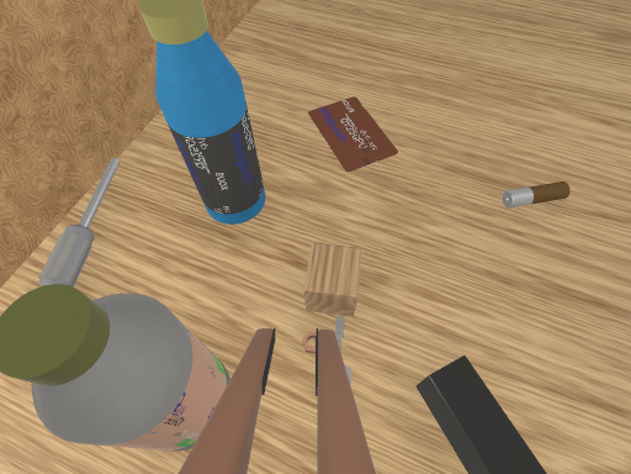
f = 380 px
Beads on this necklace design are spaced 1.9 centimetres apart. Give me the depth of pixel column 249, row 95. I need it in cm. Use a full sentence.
Pixel column 249, row 95 has a depth from the camera of 39.2 centimetres.

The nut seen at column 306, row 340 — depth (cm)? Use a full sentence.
Relative to the camera, the nut seen at column 306, row 340 sits at a depth of 25.5 centimetres.

